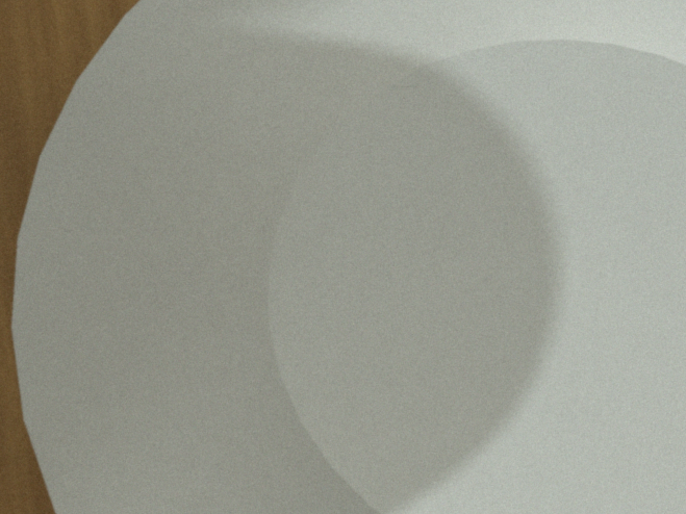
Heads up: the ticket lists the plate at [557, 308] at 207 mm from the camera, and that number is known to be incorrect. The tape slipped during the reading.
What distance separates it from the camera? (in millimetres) 222
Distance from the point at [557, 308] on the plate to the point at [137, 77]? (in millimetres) 79
